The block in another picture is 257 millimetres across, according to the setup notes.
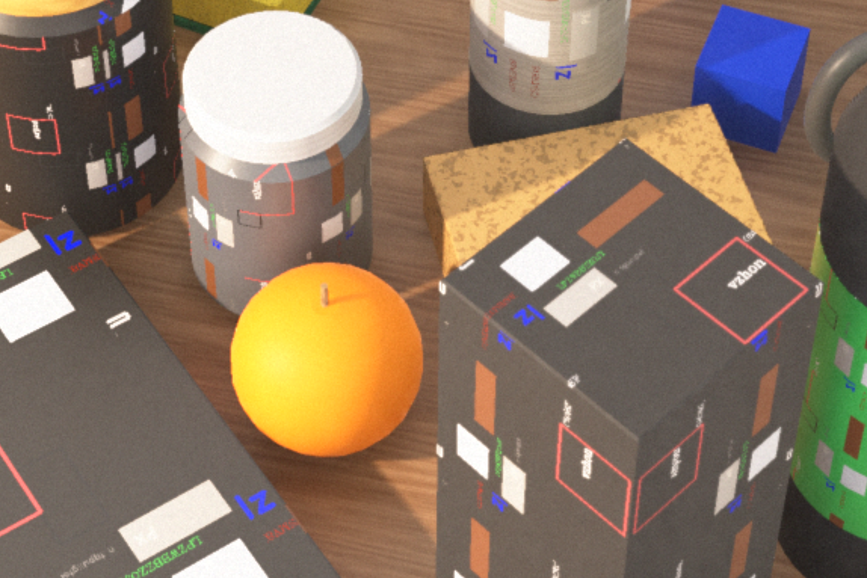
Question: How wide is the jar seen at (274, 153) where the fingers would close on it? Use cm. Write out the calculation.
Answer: Depth ≈ 87.9 cm
Edge pixels: (183, 169), (371, 151)
Apparent size = sqrt((371 - 183)^2 + (169 - 151)^2) = 189 px
Focal length ≈ 2500 px
True size = depth * apparent size / focal length = 87.9 * 189 / 2500 = 6.6 cm
